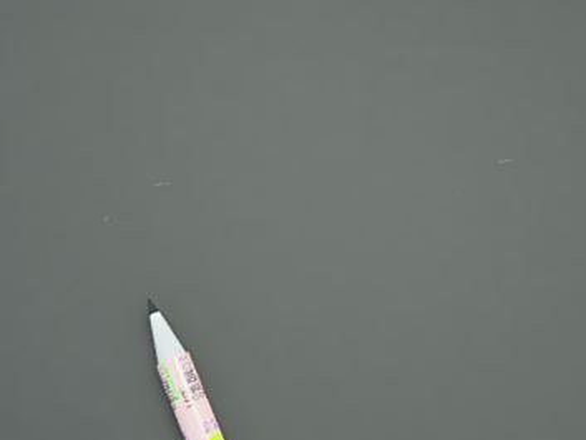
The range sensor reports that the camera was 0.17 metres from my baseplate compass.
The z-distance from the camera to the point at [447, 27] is 0.393 metres.
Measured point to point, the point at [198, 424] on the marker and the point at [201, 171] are 0.136 metres apart.
